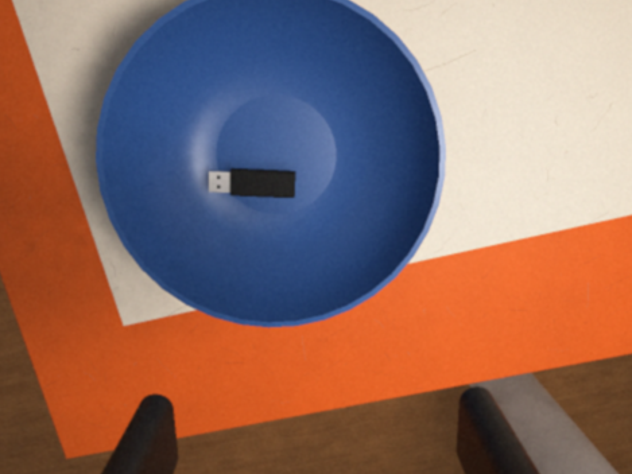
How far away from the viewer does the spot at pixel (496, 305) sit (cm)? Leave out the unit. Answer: 31.6
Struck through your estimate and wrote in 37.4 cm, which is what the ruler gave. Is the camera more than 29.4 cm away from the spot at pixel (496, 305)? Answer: Yes
